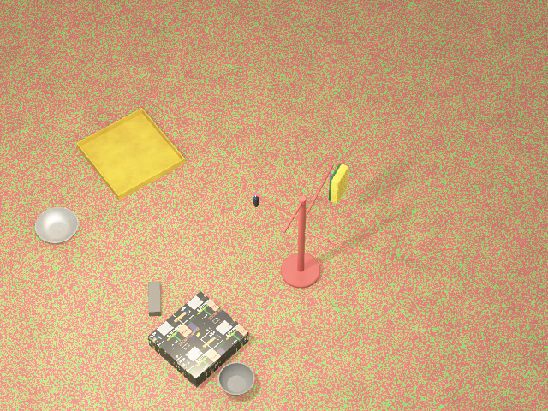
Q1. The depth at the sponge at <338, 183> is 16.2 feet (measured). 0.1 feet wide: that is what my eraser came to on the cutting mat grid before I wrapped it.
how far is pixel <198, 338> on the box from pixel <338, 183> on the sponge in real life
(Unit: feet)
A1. 2.4 feet

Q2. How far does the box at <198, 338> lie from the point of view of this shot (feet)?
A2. 15.8 feet

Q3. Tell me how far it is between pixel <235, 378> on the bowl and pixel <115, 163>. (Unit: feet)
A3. 3.4 feet

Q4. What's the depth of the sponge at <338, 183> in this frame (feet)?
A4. 16.2 feet

